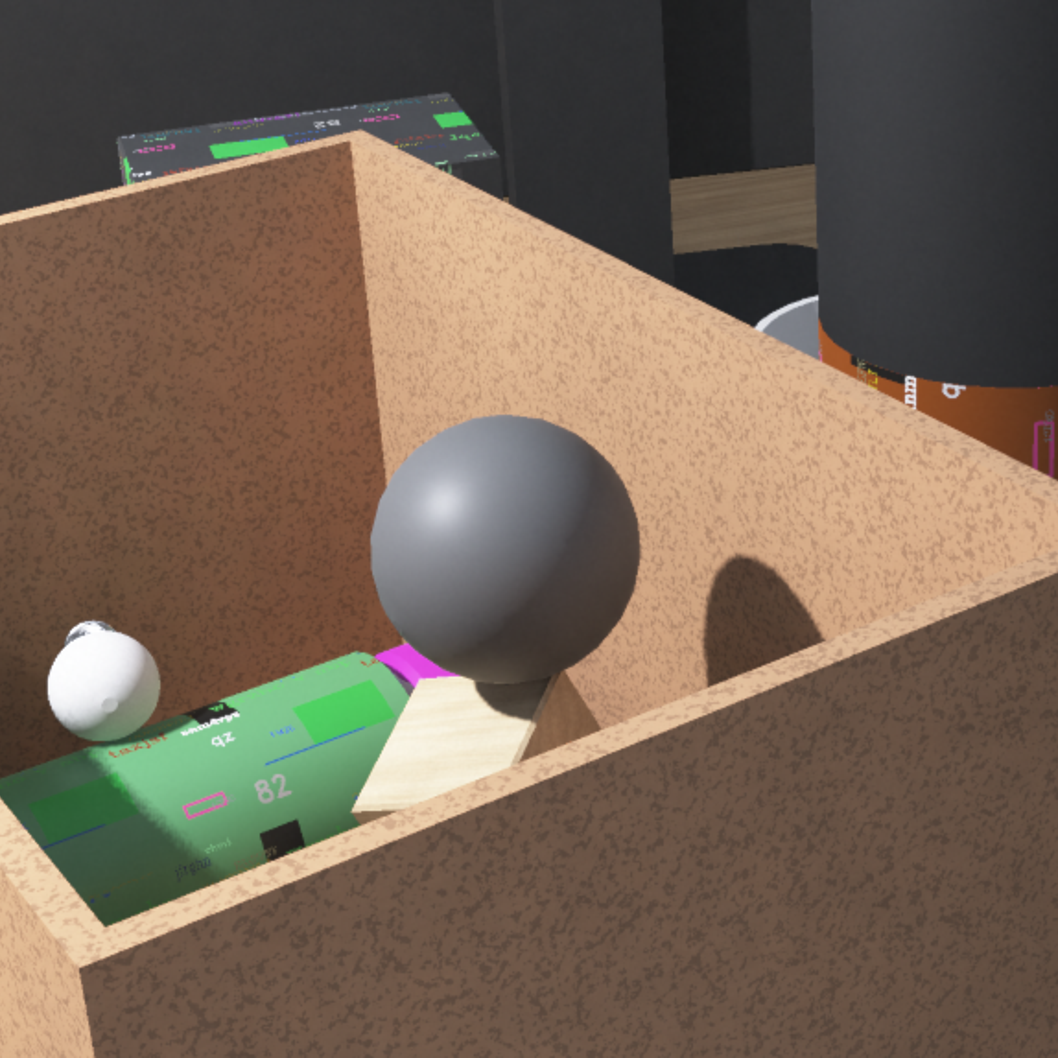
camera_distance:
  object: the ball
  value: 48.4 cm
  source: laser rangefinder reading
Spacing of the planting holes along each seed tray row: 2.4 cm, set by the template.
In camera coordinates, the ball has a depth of 48.4 cm.
